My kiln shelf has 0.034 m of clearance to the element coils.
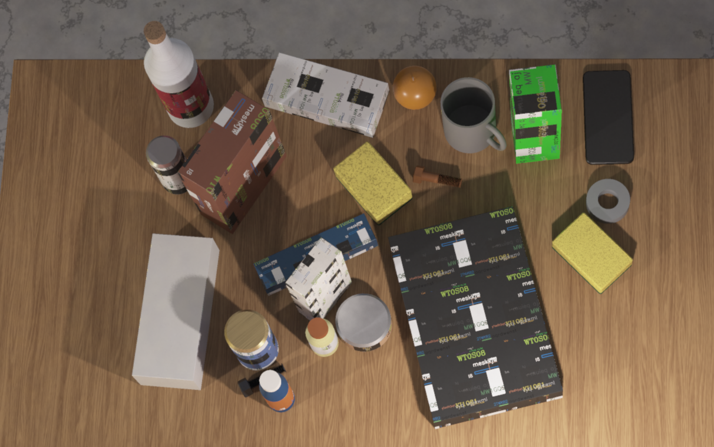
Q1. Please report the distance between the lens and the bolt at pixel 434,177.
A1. about 2.83 m

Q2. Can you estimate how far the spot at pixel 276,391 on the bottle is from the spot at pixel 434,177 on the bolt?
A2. about 0.43 m

